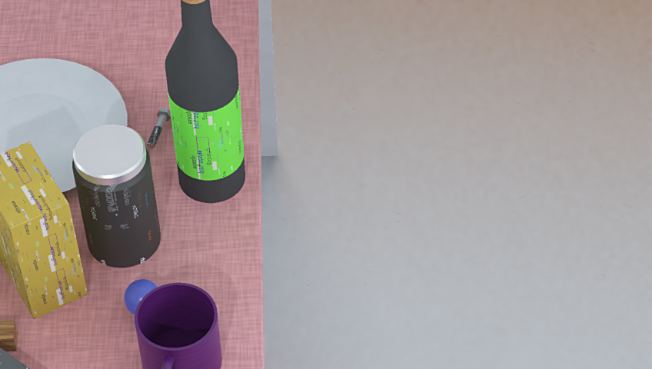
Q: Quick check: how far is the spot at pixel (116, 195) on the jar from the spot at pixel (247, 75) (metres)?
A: ~0.34 meters.
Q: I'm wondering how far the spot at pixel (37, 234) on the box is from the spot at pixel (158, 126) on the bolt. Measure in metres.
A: ~0.29 meters.
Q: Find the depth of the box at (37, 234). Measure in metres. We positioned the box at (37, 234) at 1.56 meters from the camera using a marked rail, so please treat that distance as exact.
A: 1.56 meters.
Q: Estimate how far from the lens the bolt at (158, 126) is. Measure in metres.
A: ~1.81 meters.
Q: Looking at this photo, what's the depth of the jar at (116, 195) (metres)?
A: ~1.6 meters.
